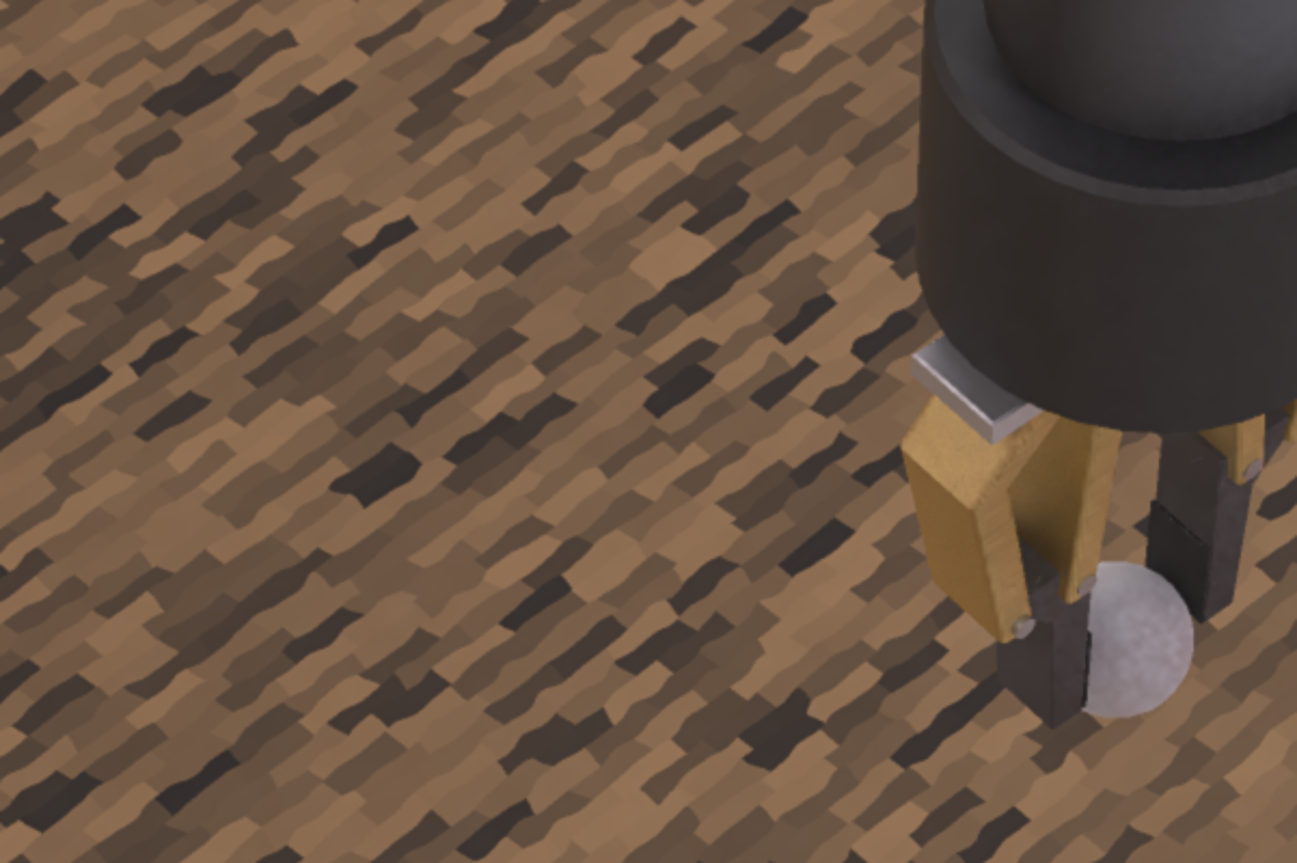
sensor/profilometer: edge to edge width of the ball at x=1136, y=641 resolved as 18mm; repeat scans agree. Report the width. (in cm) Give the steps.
True size = 1.8 cm (as stated)
So the width is 1.8 cm.
